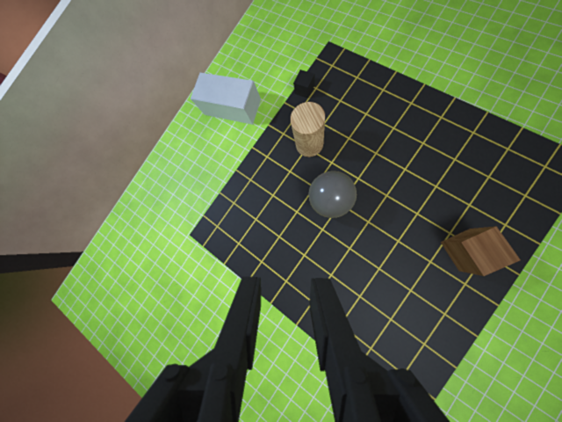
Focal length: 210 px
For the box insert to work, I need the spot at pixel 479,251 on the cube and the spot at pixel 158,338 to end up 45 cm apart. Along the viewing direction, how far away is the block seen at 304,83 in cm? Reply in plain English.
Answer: The camera is separated from the block seen at 304,83 by 34 cm.
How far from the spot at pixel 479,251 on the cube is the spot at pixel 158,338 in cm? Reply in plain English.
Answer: Straight-line distance, the spot at pixel 479,251 on the cube to the spot at pixel 158,338: 48 cm.
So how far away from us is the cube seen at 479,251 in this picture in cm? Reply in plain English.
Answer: Measured from the camera, the cube seen at 479,251 is 25 cm away.
